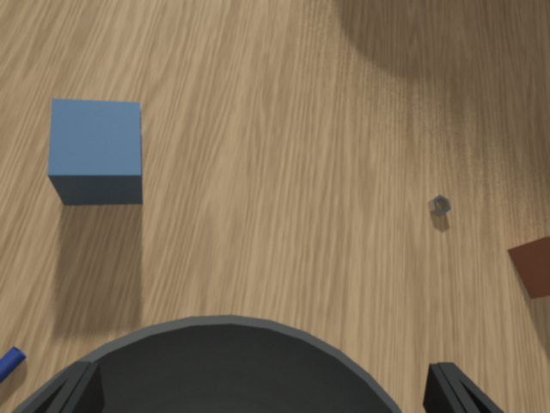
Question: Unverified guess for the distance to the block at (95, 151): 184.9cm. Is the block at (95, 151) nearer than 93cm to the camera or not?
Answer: Yes.

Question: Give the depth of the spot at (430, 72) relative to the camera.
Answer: Close to 26.5cm.

